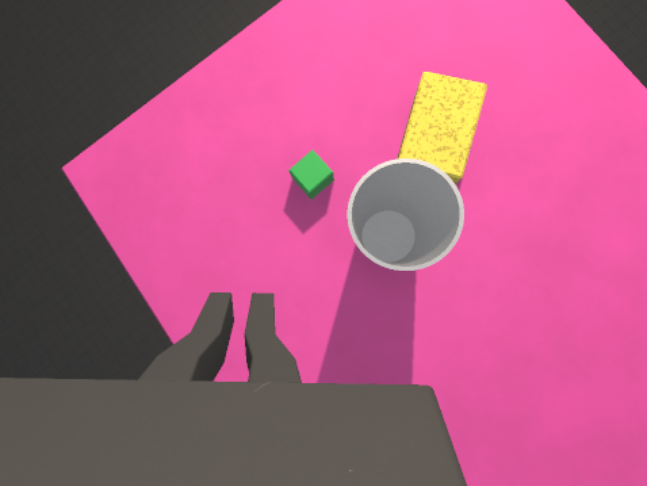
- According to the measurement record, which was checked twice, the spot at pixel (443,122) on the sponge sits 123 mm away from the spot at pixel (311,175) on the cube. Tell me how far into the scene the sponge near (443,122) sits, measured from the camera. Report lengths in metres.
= 0.383
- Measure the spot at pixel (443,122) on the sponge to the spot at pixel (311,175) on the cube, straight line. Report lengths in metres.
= 0.123
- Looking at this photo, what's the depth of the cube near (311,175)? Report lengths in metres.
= 0.393
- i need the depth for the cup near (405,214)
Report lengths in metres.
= 0.406
